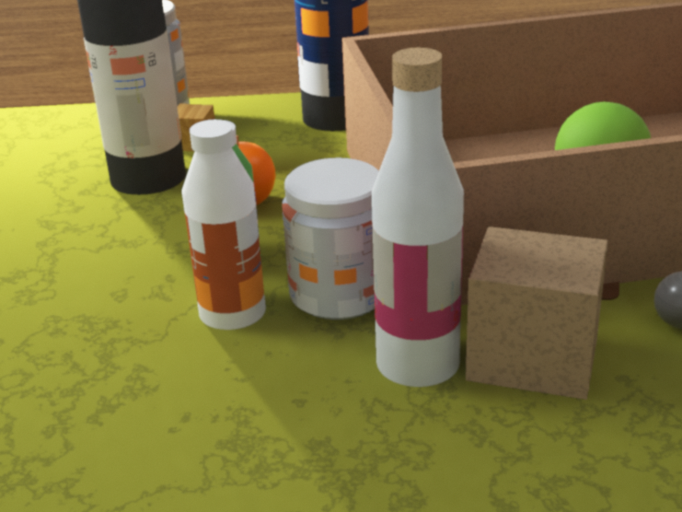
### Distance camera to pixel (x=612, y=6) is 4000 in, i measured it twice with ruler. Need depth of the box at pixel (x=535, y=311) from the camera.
26.3 in

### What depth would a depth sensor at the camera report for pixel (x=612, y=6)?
4000 in can't be right. It looks like about 161.6 in.

